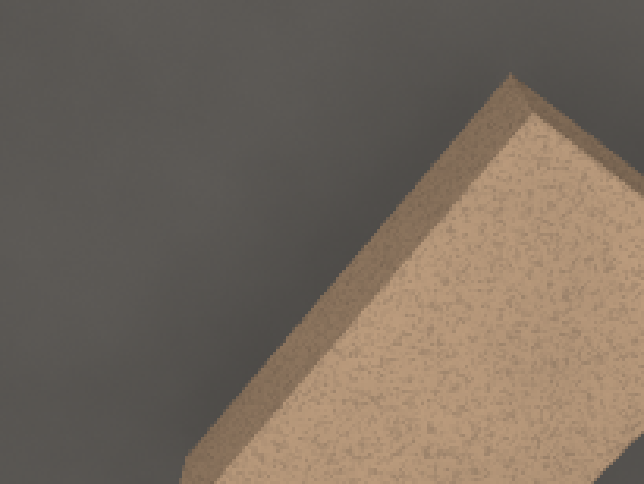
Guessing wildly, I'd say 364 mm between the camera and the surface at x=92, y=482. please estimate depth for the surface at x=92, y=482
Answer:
about 294 mm
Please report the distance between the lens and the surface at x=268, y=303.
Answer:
about 274 mm
